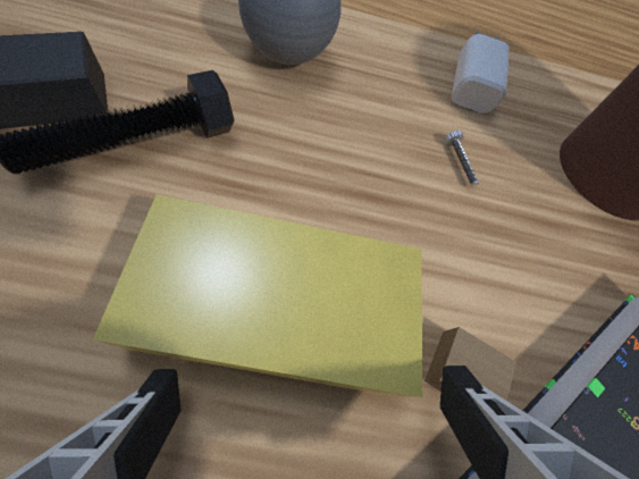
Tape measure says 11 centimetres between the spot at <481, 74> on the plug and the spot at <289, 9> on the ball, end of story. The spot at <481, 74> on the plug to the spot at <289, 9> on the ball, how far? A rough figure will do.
11 centimetres.
